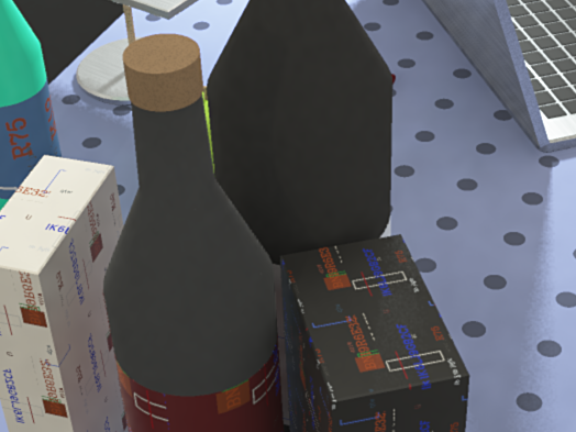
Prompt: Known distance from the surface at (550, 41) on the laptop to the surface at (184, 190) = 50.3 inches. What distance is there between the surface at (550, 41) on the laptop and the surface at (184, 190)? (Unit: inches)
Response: 50.3 inches

